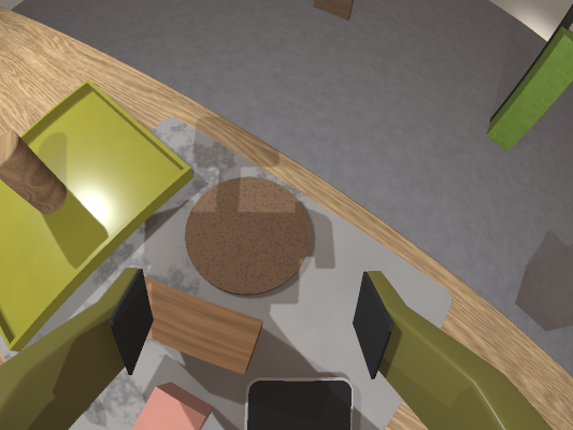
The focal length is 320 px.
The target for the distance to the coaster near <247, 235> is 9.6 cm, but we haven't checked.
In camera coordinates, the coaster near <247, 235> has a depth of 24.2 cm.
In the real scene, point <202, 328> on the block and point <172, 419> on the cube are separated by 6.4 cm, point to point.
